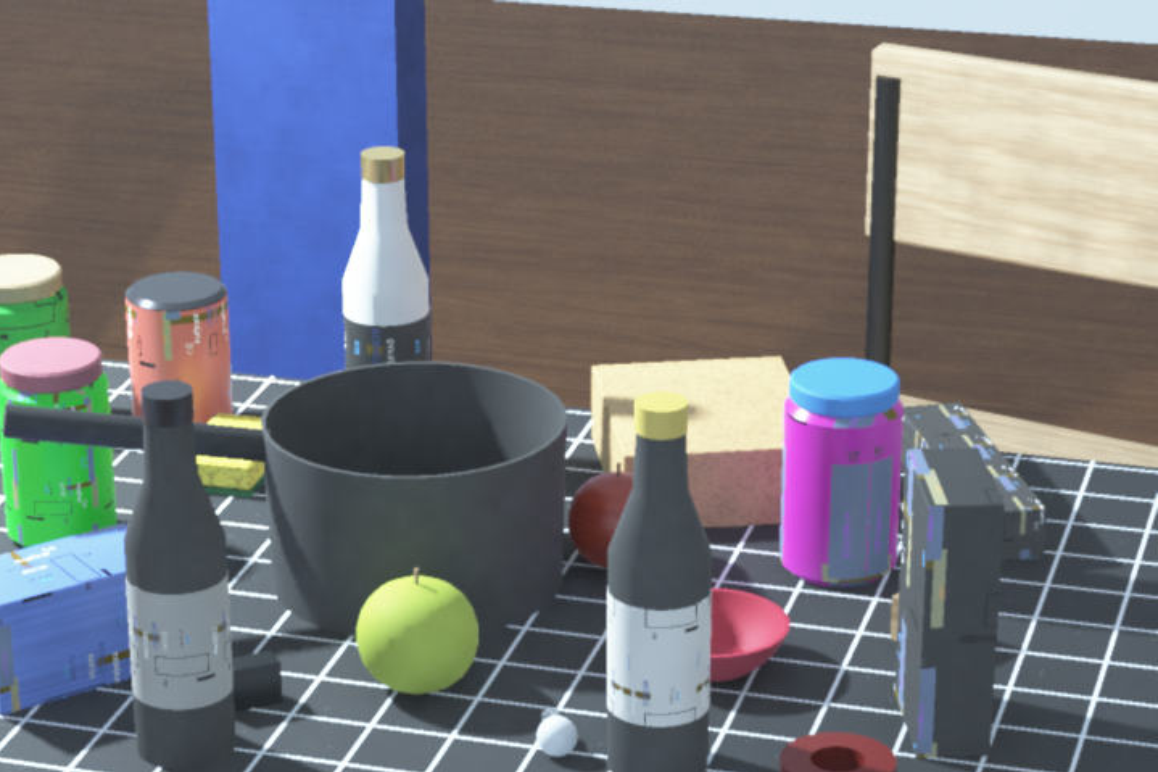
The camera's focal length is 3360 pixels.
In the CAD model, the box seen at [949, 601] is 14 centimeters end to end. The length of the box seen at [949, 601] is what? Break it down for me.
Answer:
Real size ≈ 14.0 cm (given)
No estimate is needed, so the answer is 14.0 cm.
